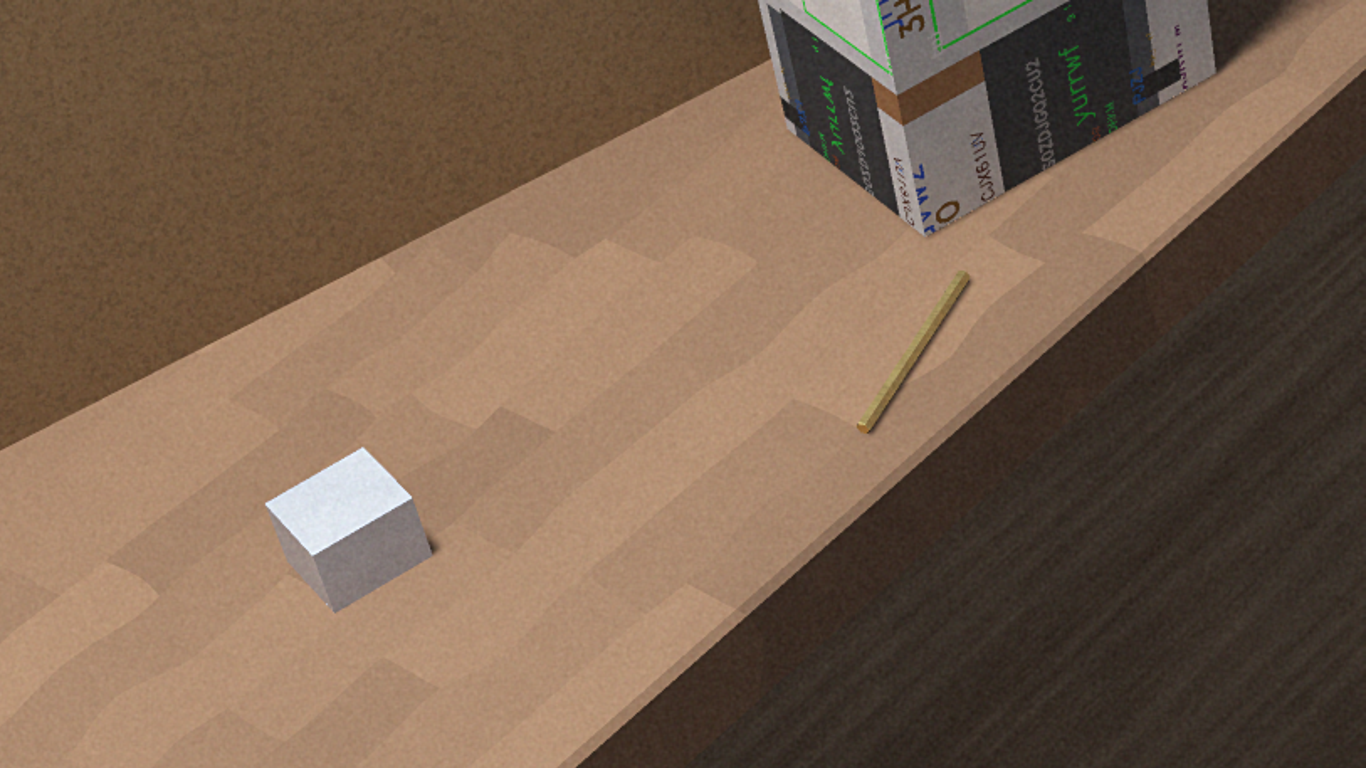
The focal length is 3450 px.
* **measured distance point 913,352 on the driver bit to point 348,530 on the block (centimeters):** 14.7
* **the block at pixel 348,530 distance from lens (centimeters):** 82.5
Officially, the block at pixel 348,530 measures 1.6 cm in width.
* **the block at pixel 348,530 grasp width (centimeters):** 1.6
